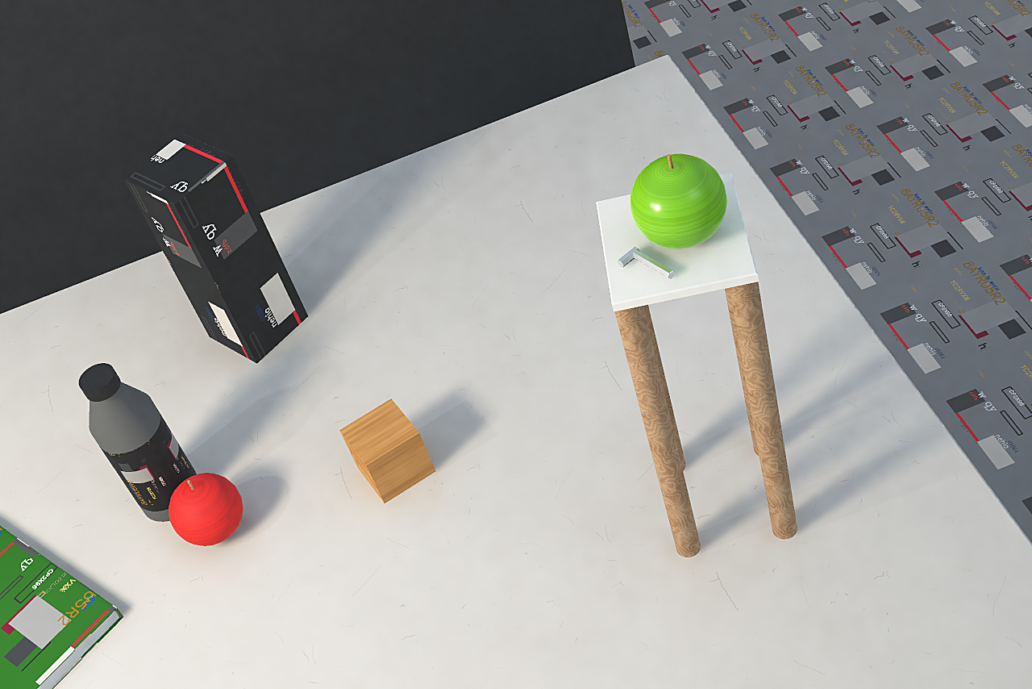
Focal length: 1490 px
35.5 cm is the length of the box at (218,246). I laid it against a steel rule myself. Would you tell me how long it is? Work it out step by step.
Actual span = 35.5 cm (as stated)
There's nothing to calculate: the length is 35.5 cm.
